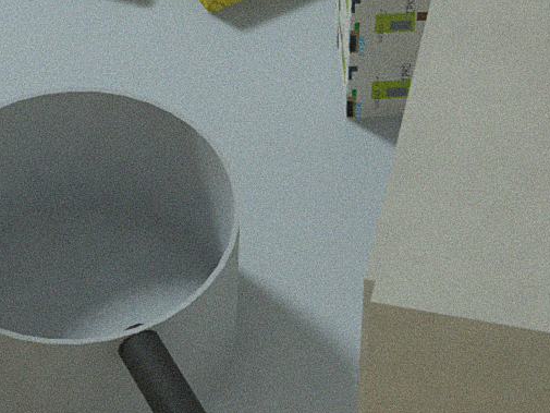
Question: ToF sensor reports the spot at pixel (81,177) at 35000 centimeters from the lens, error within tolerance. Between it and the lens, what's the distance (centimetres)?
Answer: Roughly 137.9 centimeters. The 35000 centimeters figure must have the wrong number or unit.

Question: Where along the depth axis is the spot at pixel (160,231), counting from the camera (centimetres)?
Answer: 138.4 centimeters.

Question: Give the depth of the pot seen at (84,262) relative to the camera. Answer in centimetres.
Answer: 137 centimeters.

